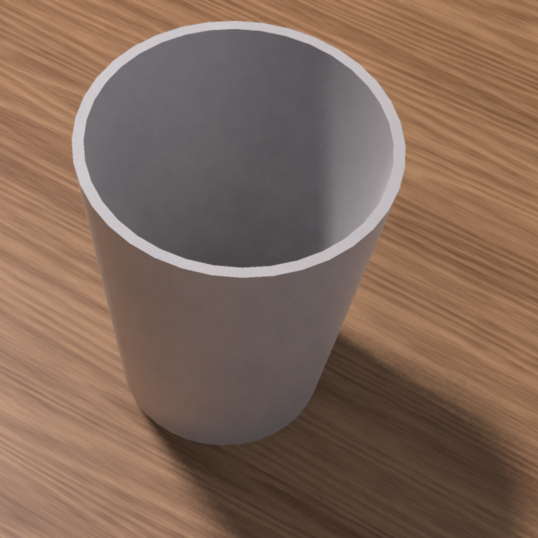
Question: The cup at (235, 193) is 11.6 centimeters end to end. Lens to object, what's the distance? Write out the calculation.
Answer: Physical size ~ 11.6 cm (your figure)
Edges: (133, 398), (289, 28)
Apparent size = sqrt((289 - 133)**2 + (398 - 28)**2) = 402 px
Focal length ~ 1720 px
Depth = focal length * physical size / apparent size = 1720 * 11.6 / 402 = 49.6 cm
